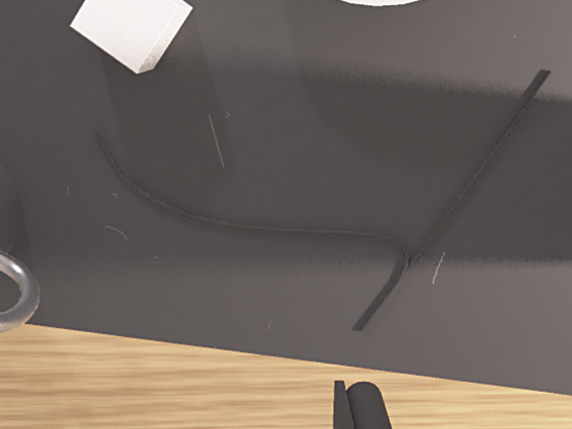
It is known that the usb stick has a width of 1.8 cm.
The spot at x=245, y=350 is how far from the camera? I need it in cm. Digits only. 41.4
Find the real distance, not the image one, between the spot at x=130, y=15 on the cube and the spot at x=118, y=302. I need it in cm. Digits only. 17.2
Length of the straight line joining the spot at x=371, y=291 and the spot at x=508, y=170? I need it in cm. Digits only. 10.2
